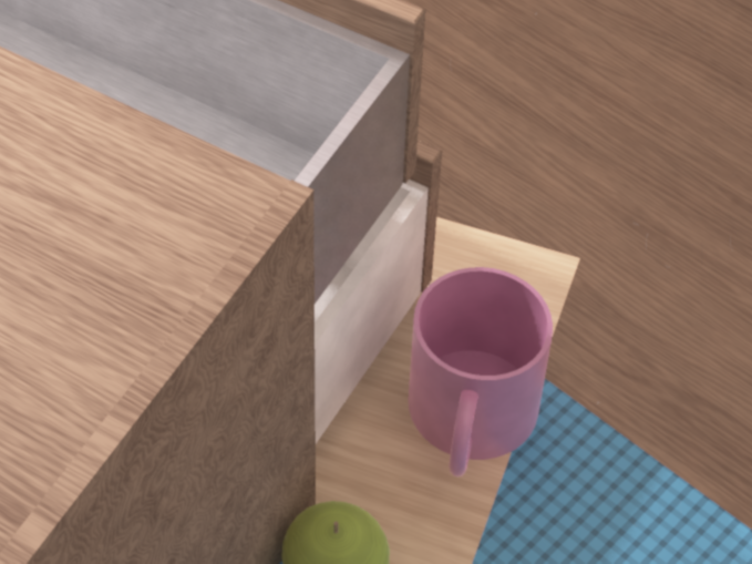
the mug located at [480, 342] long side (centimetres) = 12.1
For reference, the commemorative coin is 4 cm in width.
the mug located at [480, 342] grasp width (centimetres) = 7.9
